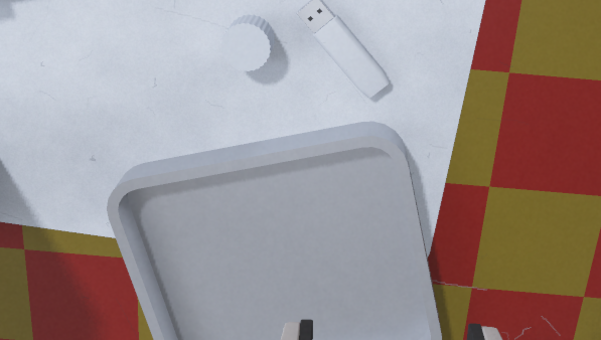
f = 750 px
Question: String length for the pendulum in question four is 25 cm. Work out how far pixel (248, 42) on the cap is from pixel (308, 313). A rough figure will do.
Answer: 15 cm

